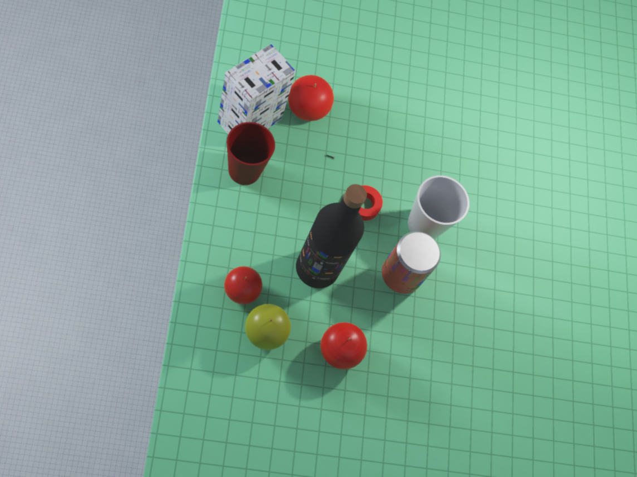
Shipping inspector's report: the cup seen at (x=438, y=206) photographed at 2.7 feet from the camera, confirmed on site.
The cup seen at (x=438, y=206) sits 2.7 feet from the camera.
